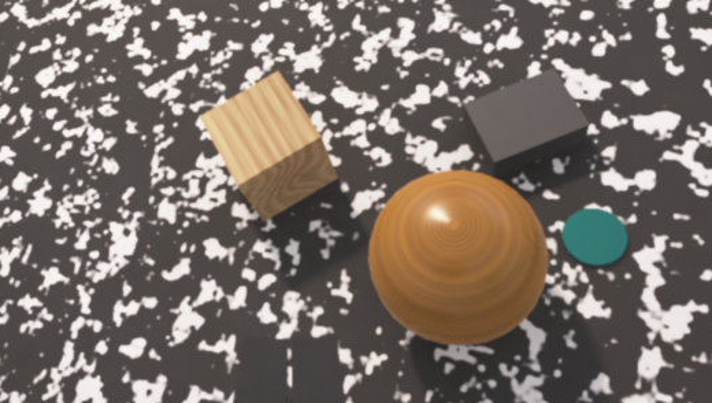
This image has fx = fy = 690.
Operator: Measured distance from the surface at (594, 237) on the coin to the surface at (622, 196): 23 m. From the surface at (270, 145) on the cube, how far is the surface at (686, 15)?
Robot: Approximately 205 mm
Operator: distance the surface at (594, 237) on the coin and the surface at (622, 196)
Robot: 23 m can't be right. It looks like about 23 mm.
